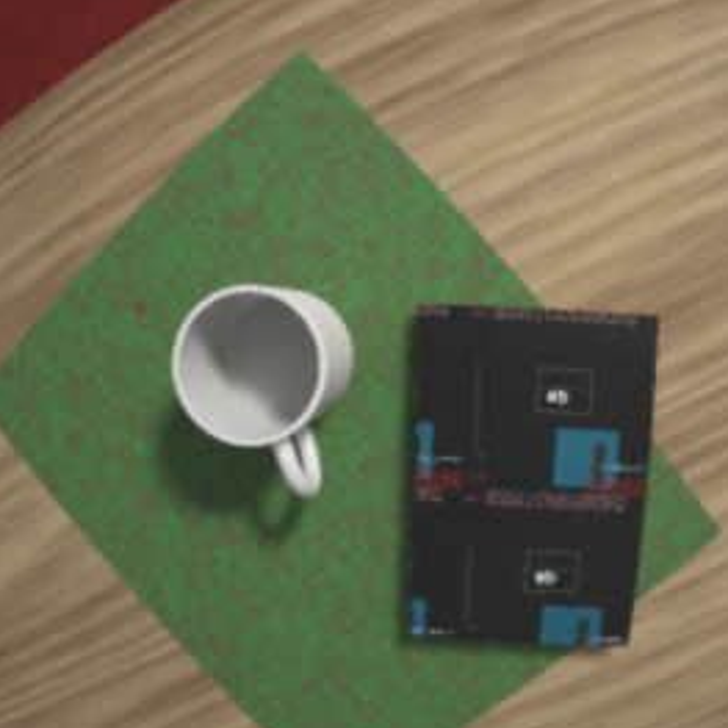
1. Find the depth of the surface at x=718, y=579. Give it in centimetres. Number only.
41.5
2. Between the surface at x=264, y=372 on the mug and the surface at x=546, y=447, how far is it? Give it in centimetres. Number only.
16.6
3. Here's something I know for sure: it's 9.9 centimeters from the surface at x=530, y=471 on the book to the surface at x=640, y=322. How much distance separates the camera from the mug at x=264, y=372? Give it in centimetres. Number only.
43.3
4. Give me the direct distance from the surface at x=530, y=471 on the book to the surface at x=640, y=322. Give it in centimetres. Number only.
9.9
